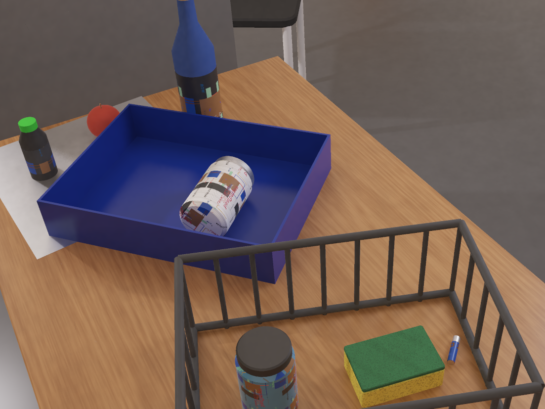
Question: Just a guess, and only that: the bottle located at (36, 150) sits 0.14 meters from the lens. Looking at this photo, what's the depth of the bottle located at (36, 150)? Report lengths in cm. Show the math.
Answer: Real span ~ 4.6 cm
Edge pixels: (23, 153), (48, 144)
Span in the image = sqrt((48 - 23)**2 + (153 - 144)**2) = 27 px
Focal length ~ 710 px
Distance = focal length * real span / span in the image = 710 * 4.6 / 27 = 121.0 cm
